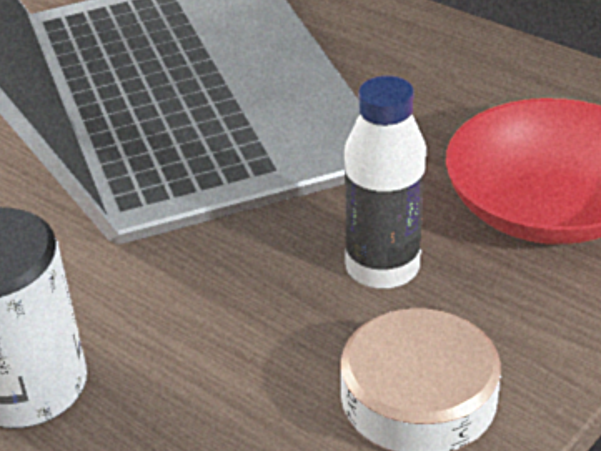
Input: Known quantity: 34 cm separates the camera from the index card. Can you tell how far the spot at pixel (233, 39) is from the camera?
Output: 95 cm
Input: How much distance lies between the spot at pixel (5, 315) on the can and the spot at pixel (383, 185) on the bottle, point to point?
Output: 23 cm
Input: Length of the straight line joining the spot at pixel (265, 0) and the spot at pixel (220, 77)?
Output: 11 cm
